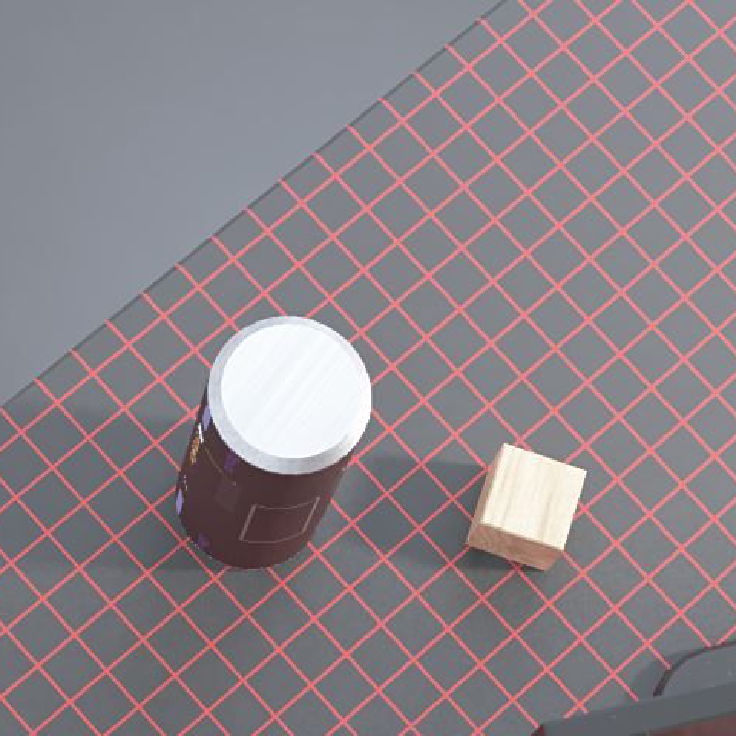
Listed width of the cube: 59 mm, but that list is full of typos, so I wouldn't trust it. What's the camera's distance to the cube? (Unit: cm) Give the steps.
Real size ≈ 3.3 cm
Endpoints: (482, 493), (571, 522)
Size in the image = √((571 − 482)² + (522 − 493)²) = 94 px
Focal length ≈ 3360 px
Distance from the camera = focal length × real size / size in the image = 3360 × 3.3 / 94 = 118.0 cm
